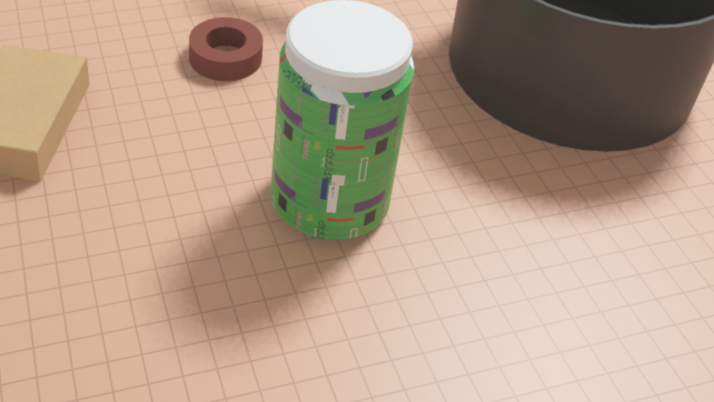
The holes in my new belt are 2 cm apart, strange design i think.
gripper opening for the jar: 7.8 cm
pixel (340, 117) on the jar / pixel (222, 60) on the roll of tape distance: 20.2 cm
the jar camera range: 56.4 cm
